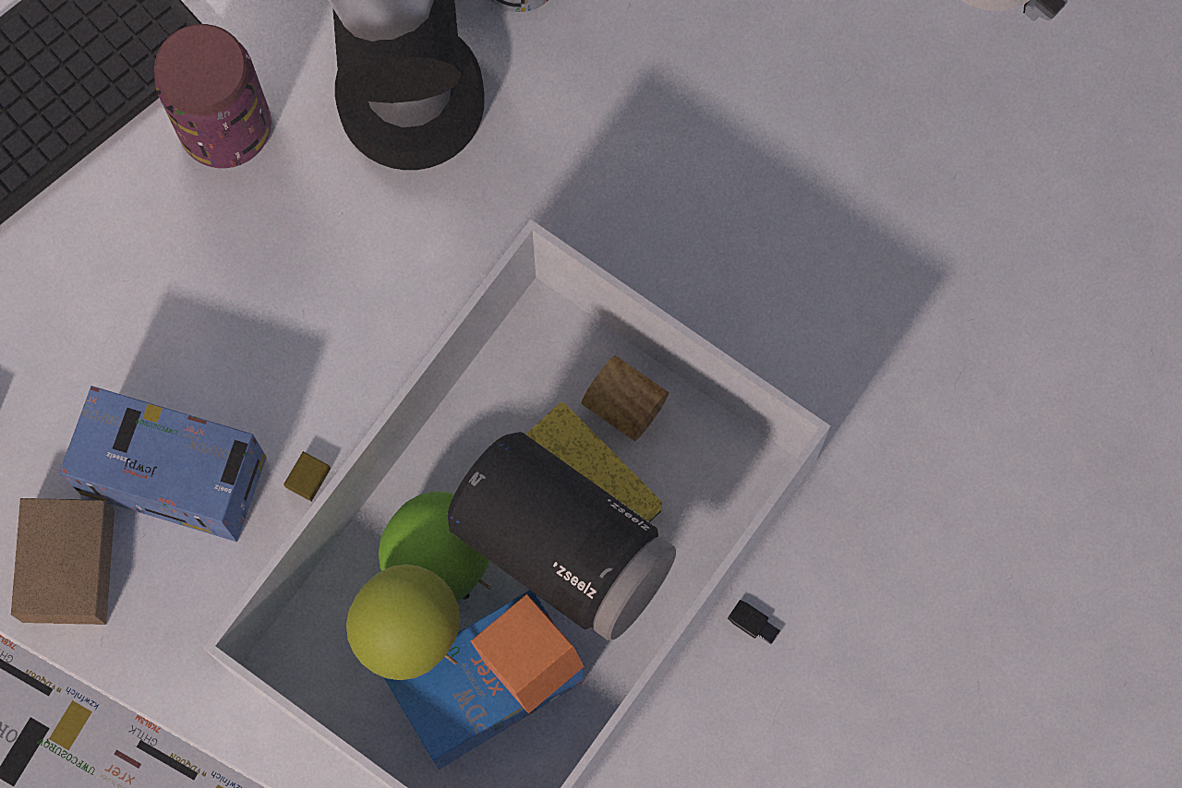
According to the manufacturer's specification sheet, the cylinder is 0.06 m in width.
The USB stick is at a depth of 2.02 m.
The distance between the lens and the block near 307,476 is 2.04 m.
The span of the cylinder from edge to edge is 0.06 m.
